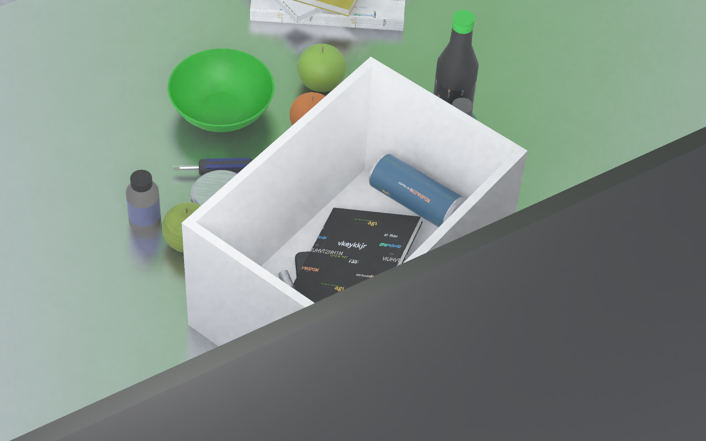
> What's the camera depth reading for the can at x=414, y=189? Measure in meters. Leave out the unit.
2.23
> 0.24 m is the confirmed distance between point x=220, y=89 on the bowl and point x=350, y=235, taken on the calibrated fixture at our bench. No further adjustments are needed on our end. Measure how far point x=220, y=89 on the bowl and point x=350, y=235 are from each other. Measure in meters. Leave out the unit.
0.24
